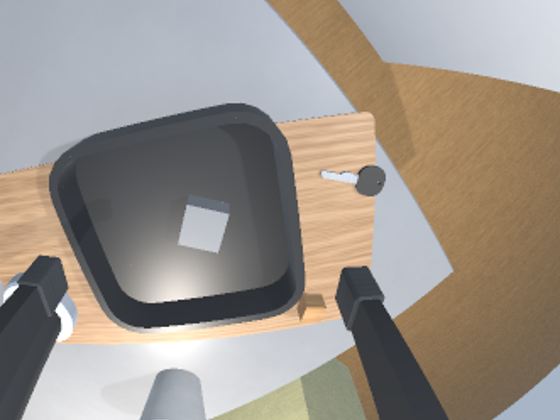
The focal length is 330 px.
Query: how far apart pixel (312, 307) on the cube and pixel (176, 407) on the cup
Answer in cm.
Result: It's about 18.2 centimetres.
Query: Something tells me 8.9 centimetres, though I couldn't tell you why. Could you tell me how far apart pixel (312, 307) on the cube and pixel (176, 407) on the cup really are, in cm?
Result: Just about 18.2 centimetres.
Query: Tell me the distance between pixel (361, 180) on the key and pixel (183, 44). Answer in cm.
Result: I get 18 centimetres.
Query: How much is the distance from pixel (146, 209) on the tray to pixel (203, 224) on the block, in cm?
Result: Just about 5.3 centimetres.
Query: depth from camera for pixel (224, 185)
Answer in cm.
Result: That's 26.1 centimetres.
